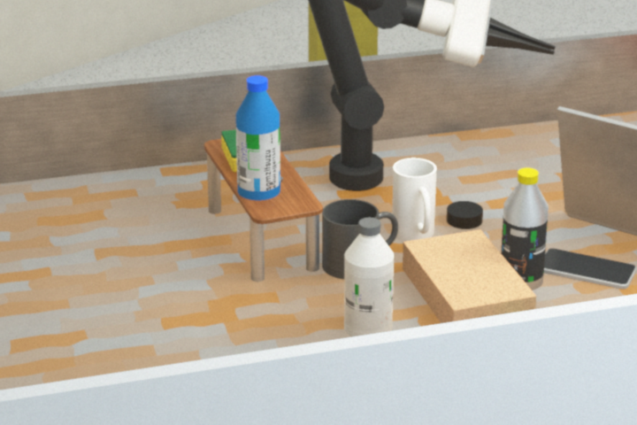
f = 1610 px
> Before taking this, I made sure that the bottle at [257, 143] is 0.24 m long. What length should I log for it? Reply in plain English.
Along its longest axis, the bottle at [257, 143] measures 0.24 m.
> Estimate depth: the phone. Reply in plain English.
Along the camera's viewing axis, the phone is 3.14 m out.
